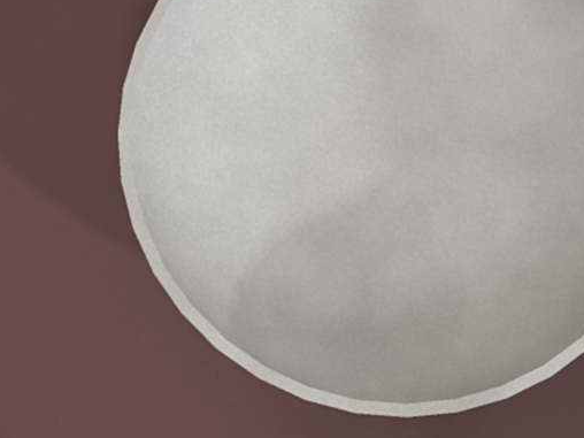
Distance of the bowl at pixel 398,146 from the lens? 31.7 cm
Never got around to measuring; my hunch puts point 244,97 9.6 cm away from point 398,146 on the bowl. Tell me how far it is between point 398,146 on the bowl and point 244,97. 4.4 cm
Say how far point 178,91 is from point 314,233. 5.3 cm
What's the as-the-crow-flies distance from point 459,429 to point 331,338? 4.3 cm
